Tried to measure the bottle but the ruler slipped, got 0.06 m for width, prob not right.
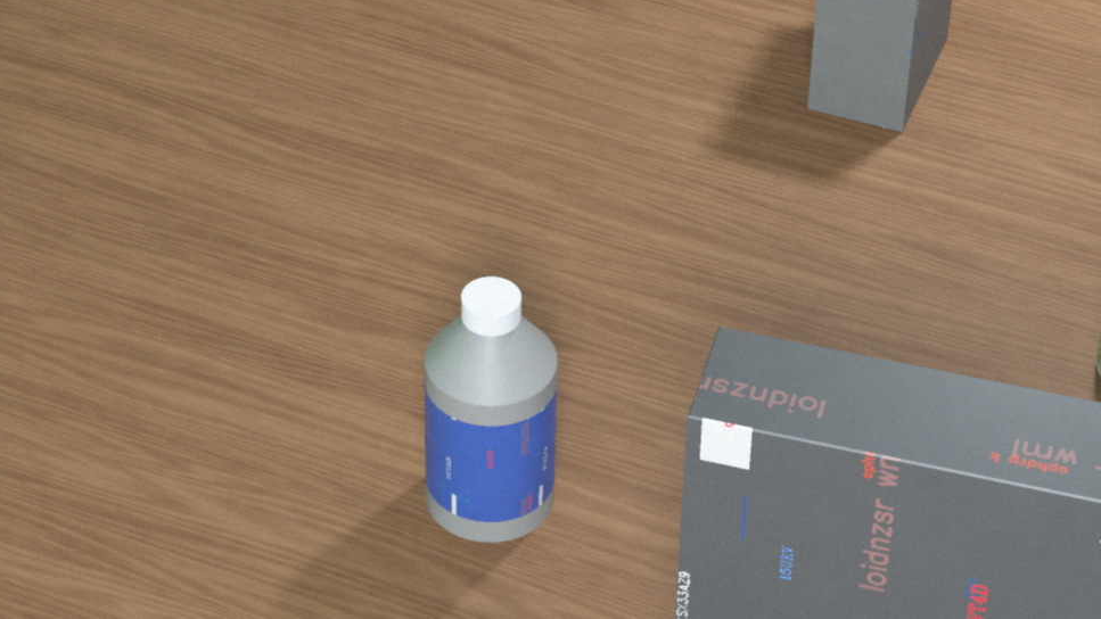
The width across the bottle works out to 0.07 m.
